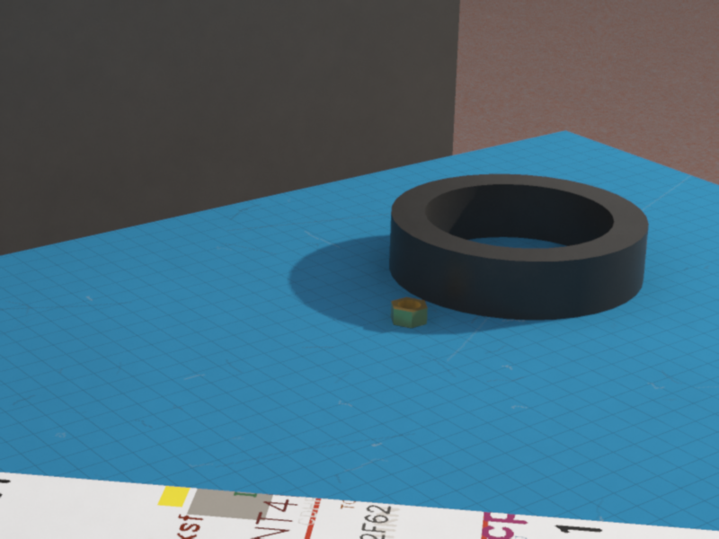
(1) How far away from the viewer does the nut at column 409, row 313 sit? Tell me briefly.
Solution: It's about 0.656m away.
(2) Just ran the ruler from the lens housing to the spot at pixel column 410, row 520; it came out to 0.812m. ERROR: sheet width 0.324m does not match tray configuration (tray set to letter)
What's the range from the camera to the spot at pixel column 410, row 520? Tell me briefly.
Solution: The stated value is 0.812m.
